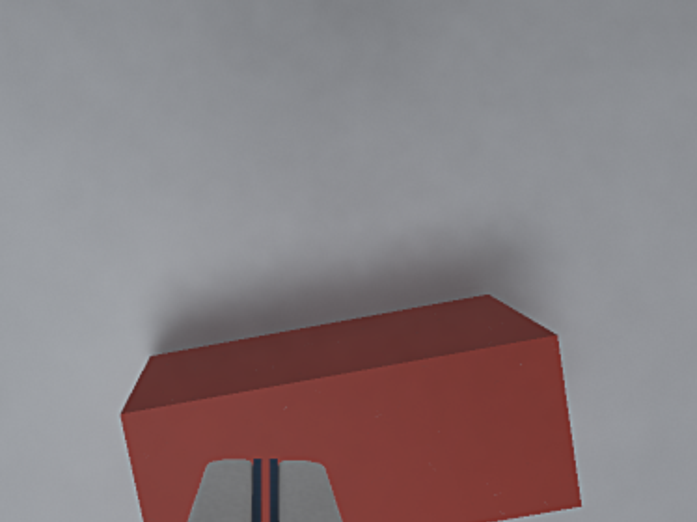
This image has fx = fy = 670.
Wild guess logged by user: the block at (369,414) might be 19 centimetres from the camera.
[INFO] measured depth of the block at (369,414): 20 centimetres
